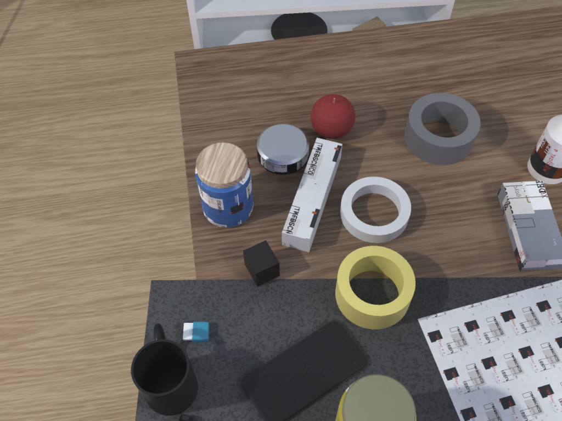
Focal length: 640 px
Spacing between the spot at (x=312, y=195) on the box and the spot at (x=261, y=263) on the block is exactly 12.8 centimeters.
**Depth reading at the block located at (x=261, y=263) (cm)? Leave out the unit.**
83.1

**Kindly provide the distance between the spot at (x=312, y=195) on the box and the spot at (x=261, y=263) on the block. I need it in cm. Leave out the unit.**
12.8

